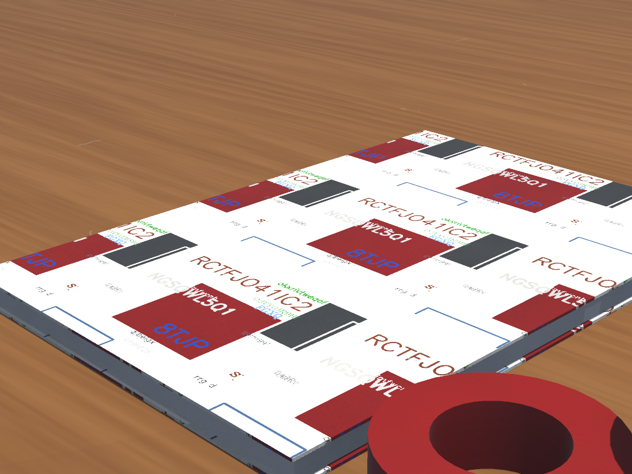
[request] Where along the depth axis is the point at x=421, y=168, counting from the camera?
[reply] The depth is 45.5 cm.
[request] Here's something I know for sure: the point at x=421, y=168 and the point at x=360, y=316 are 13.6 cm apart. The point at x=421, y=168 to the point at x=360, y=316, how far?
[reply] The answer is 13.6 cm.
